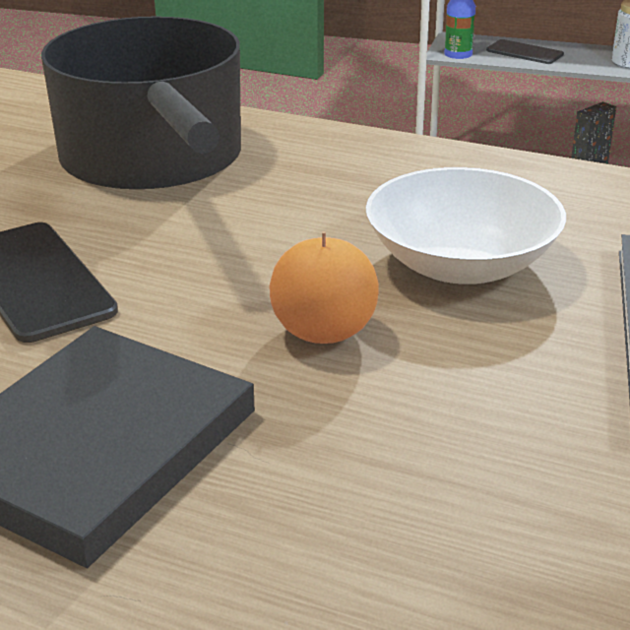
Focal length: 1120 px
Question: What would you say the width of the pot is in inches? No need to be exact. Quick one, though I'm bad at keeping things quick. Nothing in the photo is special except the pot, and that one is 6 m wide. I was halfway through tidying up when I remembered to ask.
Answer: 6 m can't be right. It looks like about 6 inches.

